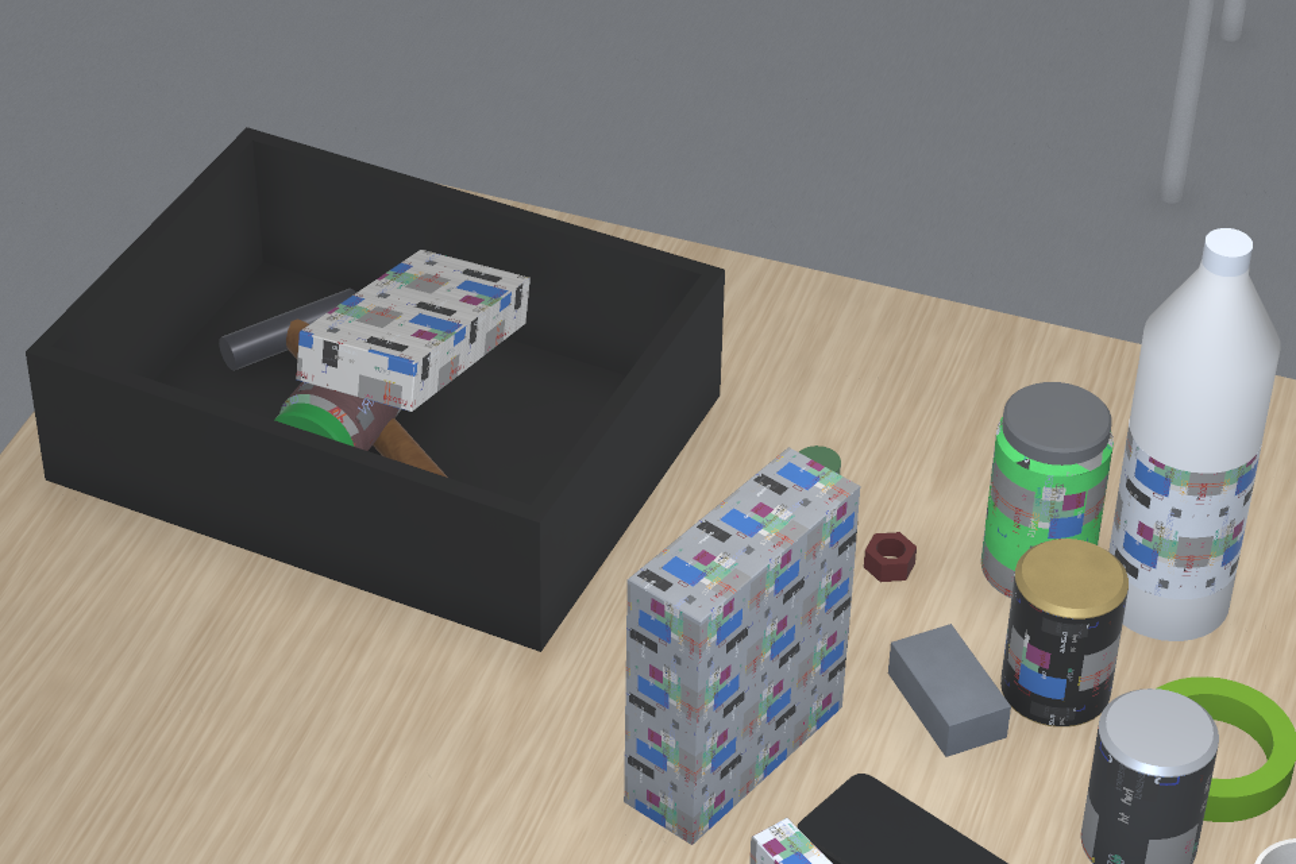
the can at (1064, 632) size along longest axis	0.13 m.
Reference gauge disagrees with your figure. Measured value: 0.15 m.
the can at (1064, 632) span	0.15 m.
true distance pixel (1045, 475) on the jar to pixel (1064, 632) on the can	0.14 m.
